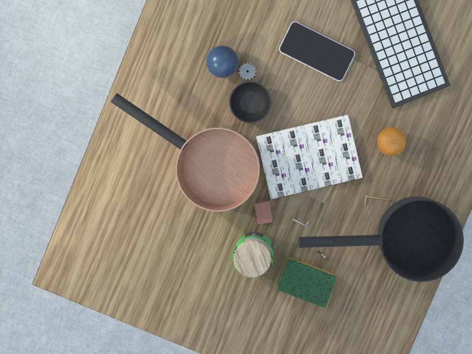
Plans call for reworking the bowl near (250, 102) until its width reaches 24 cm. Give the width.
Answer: ~9 cm
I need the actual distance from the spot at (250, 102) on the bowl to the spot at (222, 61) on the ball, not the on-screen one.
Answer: ~11 cm
